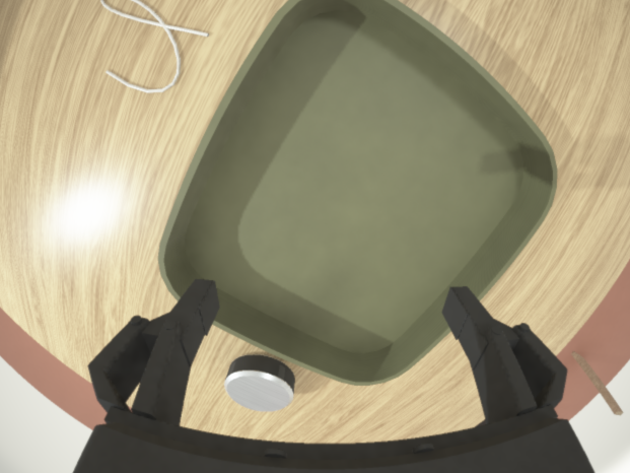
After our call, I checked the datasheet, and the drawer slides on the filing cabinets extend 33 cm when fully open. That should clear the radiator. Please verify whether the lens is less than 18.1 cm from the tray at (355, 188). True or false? false
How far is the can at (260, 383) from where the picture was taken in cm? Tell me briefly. The depth is 28.9 cm.
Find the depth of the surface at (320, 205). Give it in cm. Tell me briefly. It's about 24 cm away.
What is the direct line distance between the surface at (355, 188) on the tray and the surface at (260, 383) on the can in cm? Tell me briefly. Just about 23.3 cm.
